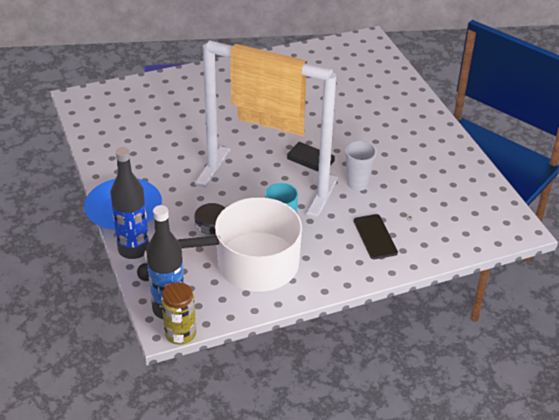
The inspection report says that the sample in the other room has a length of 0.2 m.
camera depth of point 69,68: 4.5 m.
